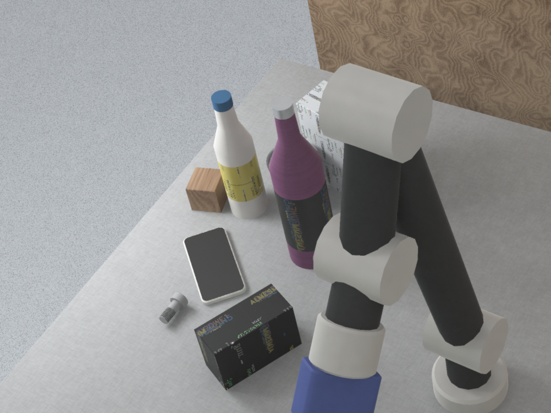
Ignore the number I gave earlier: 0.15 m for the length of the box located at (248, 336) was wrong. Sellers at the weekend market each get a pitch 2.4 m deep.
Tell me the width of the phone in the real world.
0.07 m wide.
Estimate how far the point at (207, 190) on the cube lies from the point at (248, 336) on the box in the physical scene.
Estimated: 0.33 m.
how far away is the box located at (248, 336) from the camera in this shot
Maybe 1.75 m.
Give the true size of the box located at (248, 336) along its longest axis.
around 0.14 m
